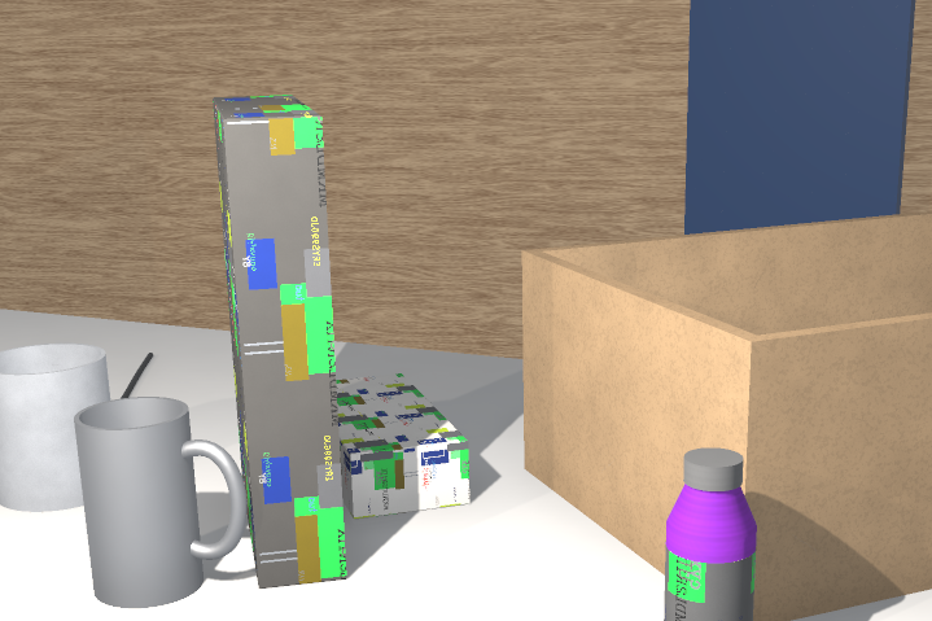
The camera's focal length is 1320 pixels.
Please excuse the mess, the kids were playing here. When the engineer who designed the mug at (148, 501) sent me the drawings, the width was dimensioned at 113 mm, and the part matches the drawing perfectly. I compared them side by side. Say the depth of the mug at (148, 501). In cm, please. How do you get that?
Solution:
Actual span = 11.3 cm, as given
Edge pixels: (84, 509), (243, 490)
Span in pixels = sqrt((243 - 84)^2 + (509 - 490)^2) = 160 px
Distance = focal length * actual span / span in pixels = 1320 * 11.3 / 160 = 93.2 cm
